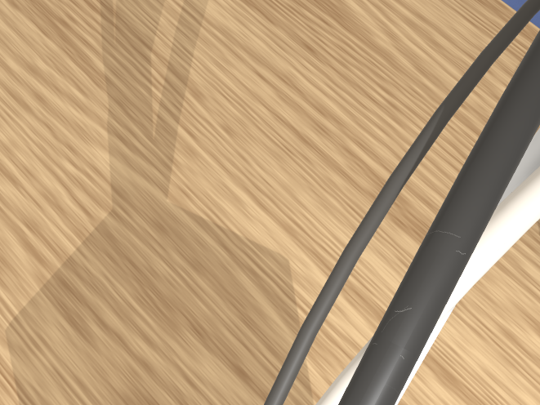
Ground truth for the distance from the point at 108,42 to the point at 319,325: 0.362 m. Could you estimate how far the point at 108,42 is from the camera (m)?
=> Approximately 0.61 m
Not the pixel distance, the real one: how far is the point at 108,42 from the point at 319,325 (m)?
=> 0.362 m
